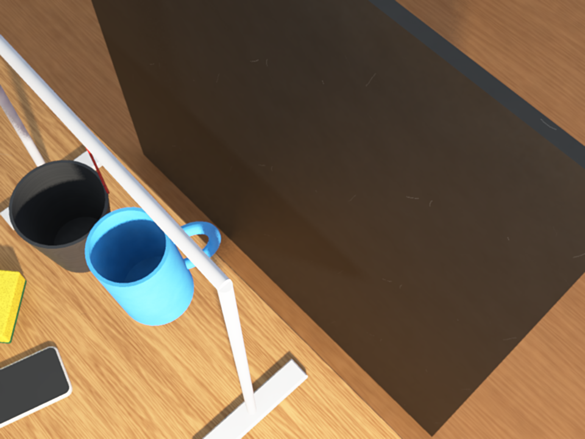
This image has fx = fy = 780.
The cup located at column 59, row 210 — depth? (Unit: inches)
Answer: 31.3 in
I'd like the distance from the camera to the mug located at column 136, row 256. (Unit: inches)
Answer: 27.2 in
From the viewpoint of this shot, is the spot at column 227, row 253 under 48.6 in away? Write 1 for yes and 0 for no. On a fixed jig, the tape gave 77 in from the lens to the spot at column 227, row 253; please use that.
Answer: 0
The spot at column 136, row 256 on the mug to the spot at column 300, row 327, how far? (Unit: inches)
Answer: 47.7 in
